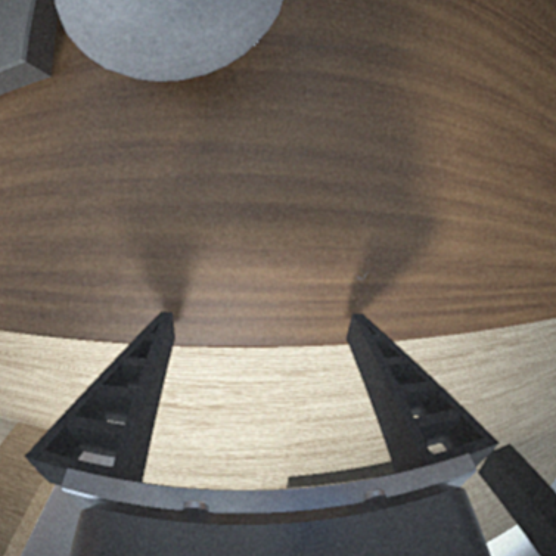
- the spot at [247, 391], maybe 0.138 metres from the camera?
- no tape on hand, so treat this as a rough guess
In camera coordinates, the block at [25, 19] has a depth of 0.055 metres.
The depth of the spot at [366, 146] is 0.109 metres.
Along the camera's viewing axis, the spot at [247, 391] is 1.174 metres out.
